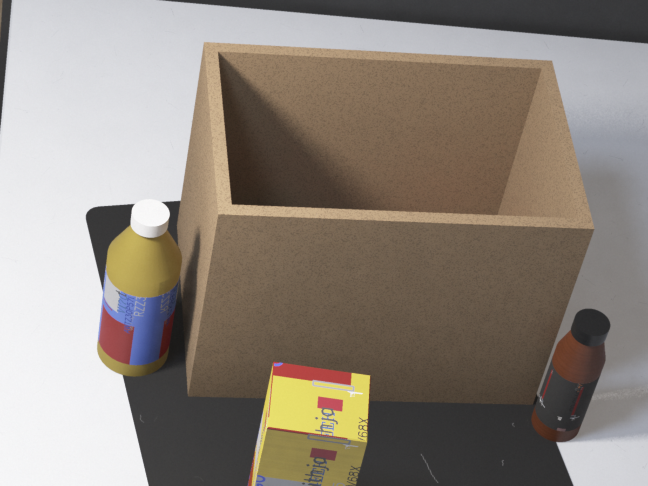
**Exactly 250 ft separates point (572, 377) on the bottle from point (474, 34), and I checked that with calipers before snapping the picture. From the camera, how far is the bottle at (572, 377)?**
5.7 ft.

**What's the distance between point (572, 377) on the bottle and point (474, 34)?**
About 1.8 ft, going by the photo. Is 250 ft a typo?

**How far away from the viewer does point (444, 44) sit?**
7 ft.

